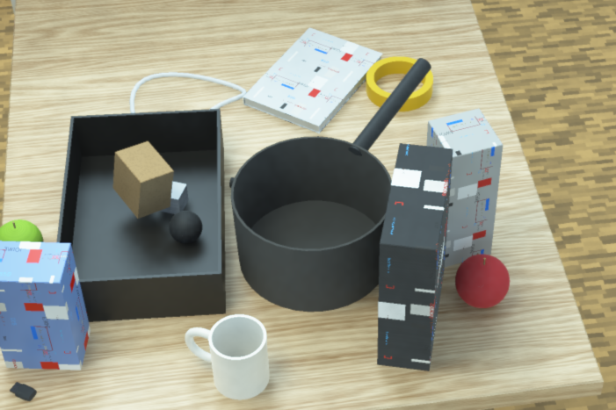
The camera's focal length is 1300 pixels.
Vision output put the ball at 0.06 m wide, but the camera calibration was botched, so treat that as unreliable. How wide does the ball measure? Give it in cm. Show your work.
Depth ≈ 165.5 cm
Endpoints: (173, 238), (197, 215)
Apparent size = √((197 − 173)² + (238 − 215)²) = 33 px
Actual size = depth × apparent size / focal length = 165.5 × 33 / 1300 = 4.2 cm
